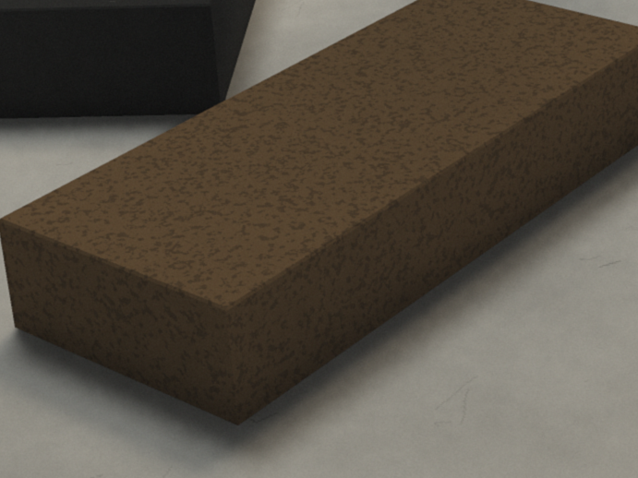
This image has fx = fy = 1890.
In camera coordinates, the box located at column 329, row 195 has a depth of 62 centimeters.
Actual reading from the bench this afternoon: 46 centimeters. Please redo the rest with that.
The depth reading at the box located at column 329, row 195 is 46 centimeters.
